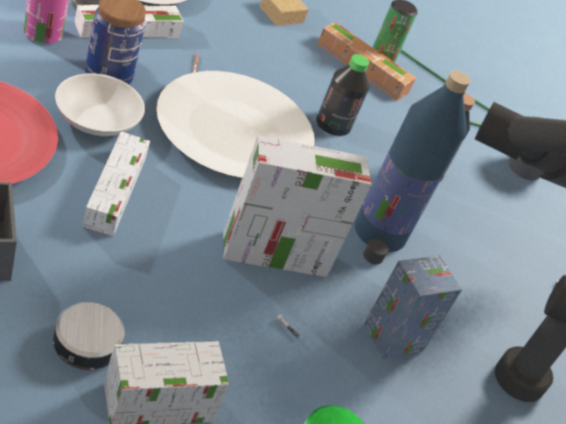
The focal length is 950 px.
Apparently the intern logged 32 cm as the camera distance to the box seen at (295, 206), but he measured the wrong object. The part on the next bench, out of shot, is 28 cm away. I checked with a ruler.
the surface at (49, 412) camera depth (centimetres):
112
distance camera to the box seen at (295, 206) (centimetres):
130
